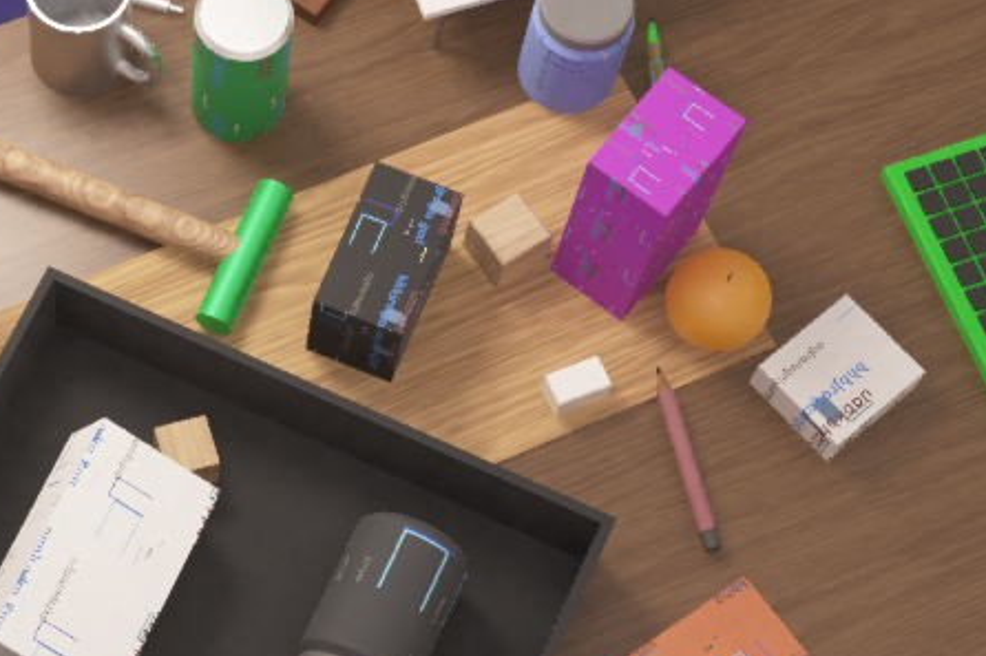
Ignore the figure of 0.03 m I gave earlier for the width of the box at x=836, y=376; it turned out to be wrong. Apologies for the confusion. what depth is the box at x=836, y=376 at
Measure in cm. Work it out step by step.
Physical span ≈ 9.1 cm
Edges: (790, 422), (884, 329)
Apparent span = √((884 − 790)² + (422 − 329)²) = 132 px
Focal length ≈ 2570 px
Distance from the camera = focal length × physical span / apparent span = 2570 × 9.1 / 132 = 177.2 cm
